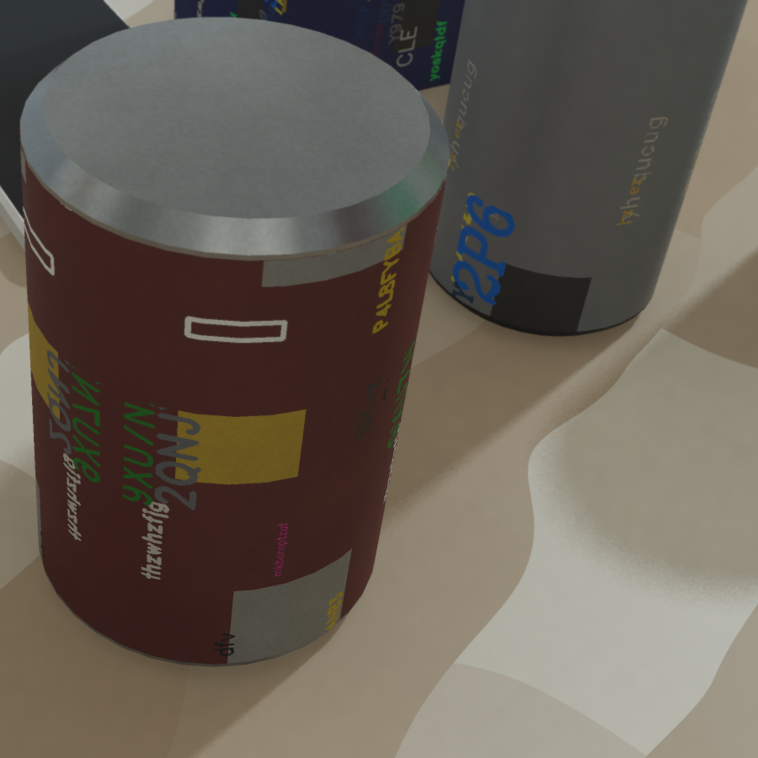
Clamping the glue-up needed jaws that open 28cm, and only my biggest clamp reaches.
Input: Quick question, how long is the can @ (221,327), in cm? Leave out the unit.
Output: 12.5
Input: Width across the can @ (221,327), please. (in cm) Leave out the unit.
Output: 7
